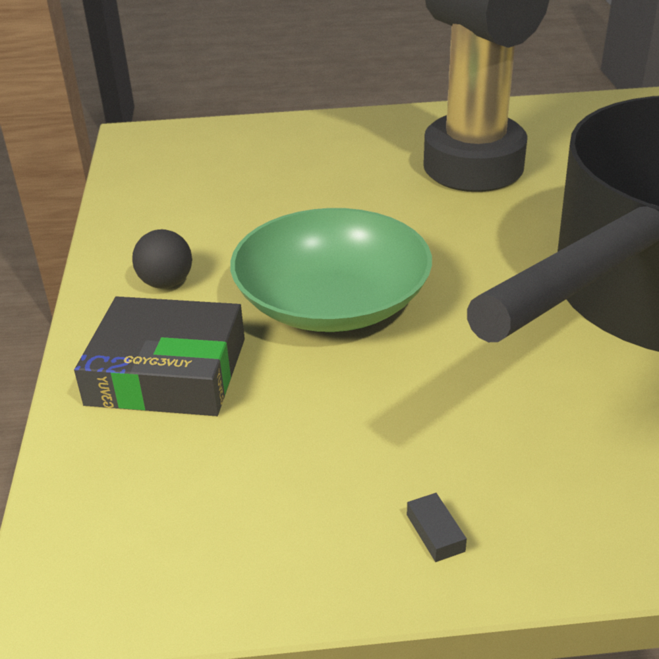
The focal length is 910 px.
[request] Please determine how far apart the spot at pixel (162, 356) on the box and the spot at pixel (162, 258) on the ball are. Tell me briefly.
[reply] 10cm
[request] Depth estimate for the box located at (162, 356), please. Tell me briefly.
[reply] Approximately 51.2cm.
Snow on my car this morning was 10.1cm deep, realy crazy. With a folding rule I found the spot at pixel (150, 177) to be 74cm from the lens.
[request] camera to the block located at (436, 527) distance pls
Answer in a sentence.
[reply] The camera is 43cm from the block located at (436, 527).
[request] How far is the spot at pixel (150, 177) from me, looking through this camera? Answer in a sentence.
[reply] It's 74cm, as stated.
